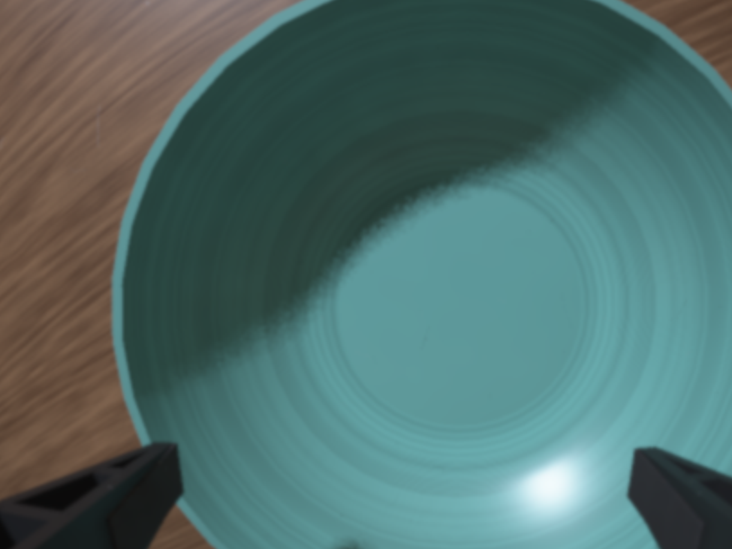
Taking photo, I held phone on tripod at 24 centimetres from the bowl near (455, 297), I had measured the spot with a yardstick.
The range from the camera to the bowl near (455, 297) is 24 centimetres.
